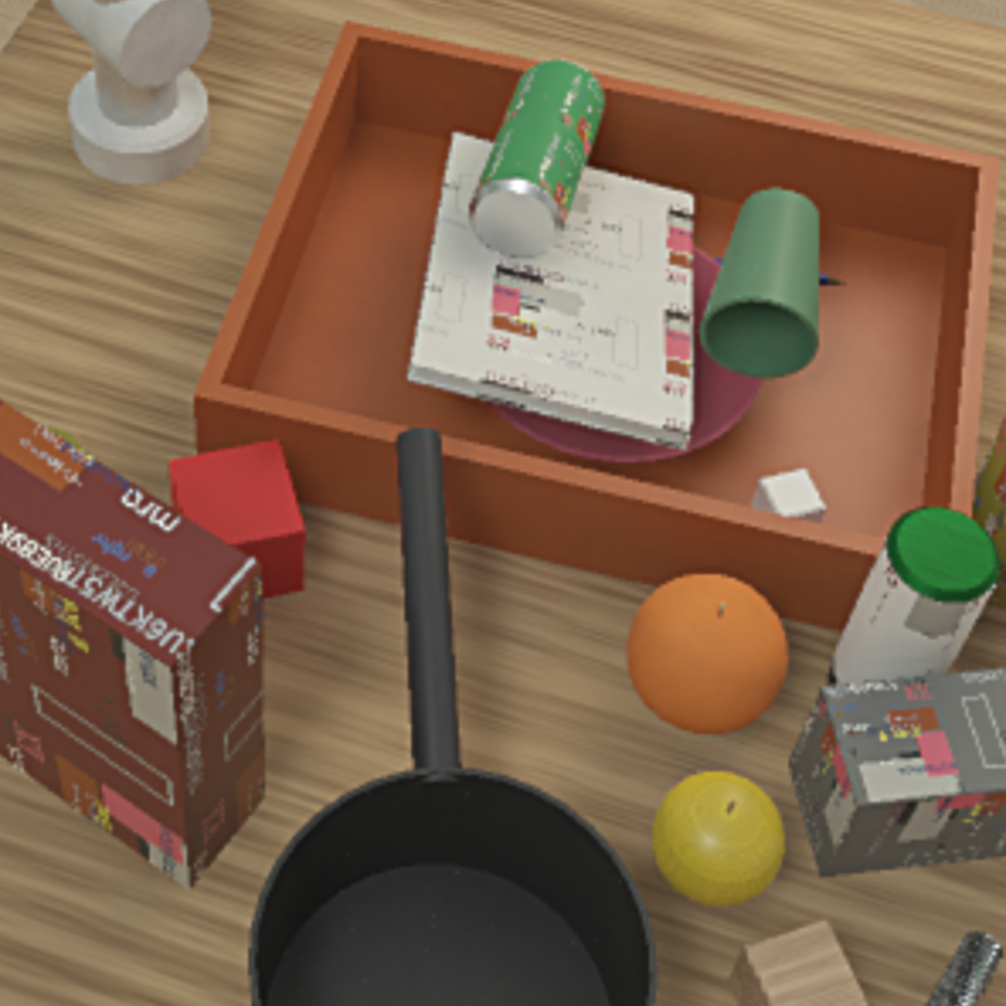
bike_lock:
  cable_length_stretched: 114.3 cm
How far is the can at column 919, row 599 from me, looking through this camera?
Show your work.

Physical size ~ 5.0 cm
Edges: (864, 585), (967, 630)
Size in pixels = sqrt((967 - 864)**2 + (630 - 585)**2) = 112 px
Focal length ~ 1940 px
Distance = focal length * physical size / size in pixels = 1940 * 5.0 / 112 = 86.6 cm
